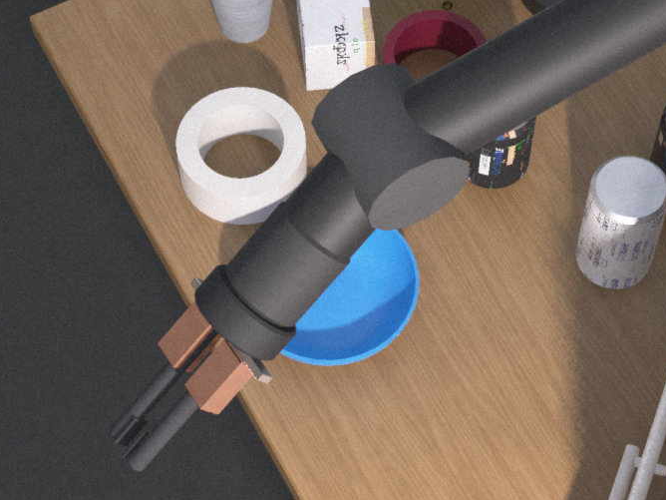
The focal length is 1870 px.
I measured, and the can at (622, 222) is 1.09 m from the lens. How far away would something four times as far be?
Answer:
4.36 m.
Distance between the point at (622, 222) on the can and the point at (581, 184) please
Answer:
0.11 m.
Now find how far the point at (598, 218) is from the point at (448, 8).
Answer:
0.23 m.
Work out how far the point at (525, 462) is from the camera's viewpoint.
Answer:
1.11 m.
